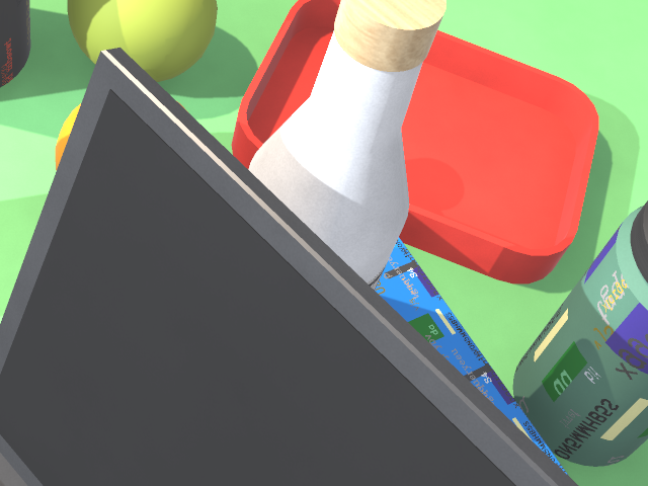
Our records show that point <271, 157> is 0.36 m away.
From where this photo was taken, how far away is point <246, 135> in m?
0.536 m.
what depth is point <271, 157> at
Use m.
0.36 m from the camera.
